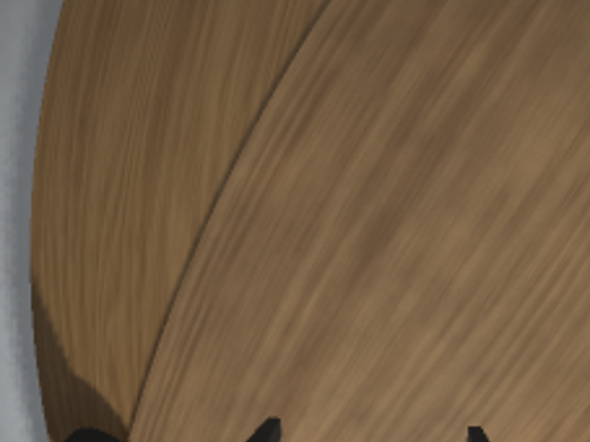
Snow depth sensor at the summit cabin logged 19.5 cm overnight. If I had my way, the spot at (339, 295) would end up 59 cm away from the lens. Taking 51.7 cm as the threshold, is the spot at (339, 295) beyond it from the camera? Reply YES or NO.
NO.
